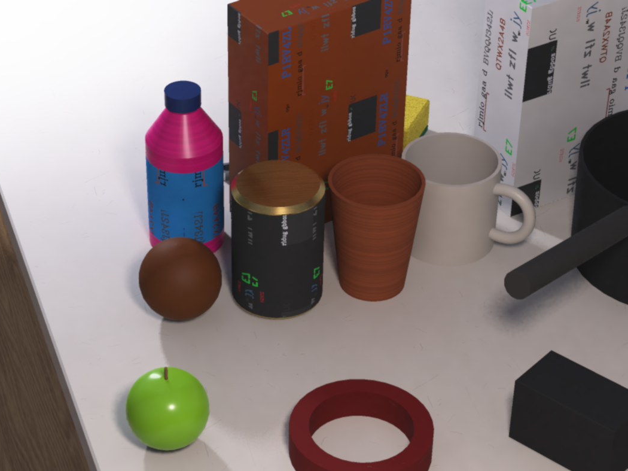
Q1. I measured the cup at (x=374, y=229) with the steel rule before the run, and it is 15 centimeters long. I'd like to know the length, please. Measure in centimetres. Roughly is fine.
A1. 15

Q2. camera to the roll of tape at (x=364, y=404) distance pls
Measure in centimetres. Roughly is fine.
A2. 164

